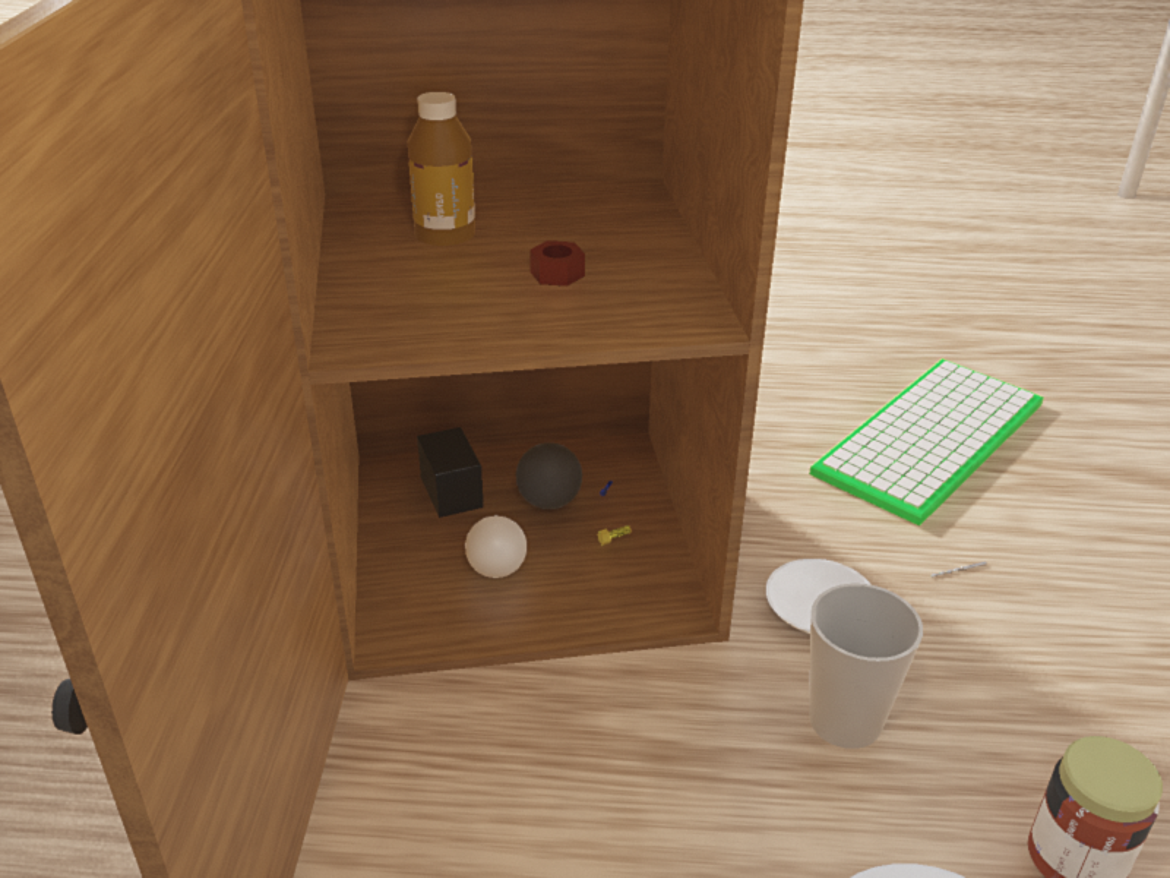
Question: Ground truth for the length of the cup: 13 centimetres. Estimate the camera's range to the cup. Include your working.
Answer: Physical span = 13.0 cm (from the question)
Edge pixels: (864, 747), (867, 584)
Span in the image = √((867 − 864)² + (747 − 584)²) = 163 px
Focal length ≈ 1120 px
Depth = focal length × physical span / span in the image = 1120 × 13.0 / 163 = 89.3 cm
